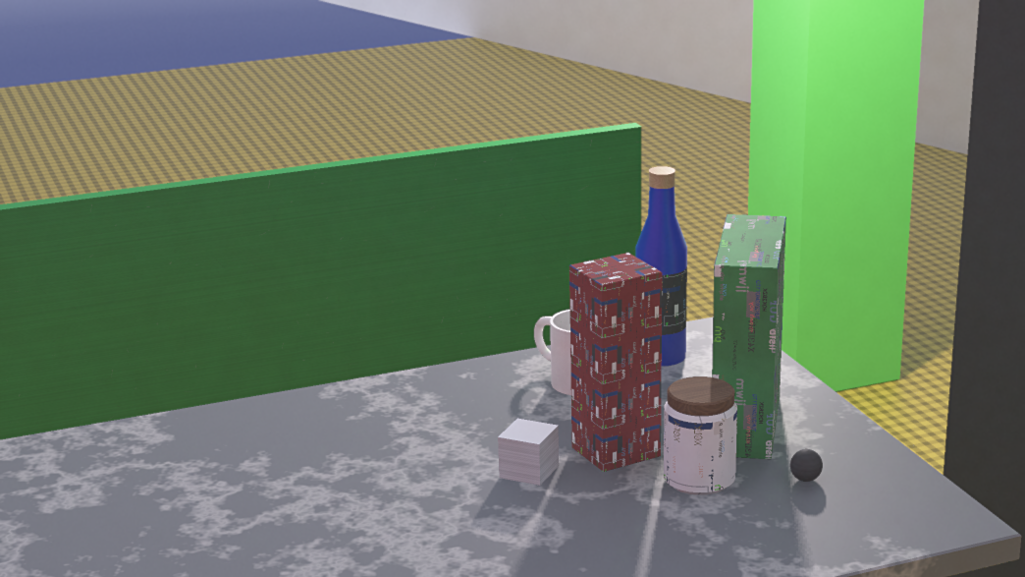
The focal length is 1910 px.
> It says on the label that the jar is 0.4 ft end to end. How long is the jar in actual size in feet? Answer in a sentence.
The answer is 0.4 ft.
